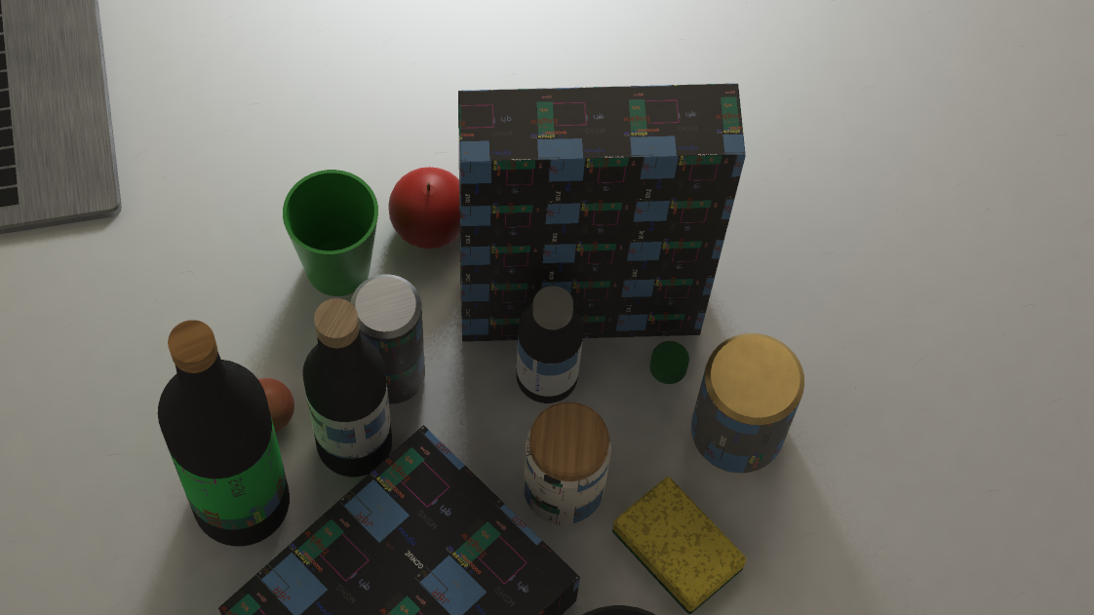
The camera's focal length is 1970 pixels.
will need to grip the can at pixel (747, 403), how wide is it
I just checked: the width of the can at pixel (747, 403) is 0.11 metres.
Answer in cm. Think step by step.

Actual size ~ 11.0 cm (given)
Answer: 11.0 cm
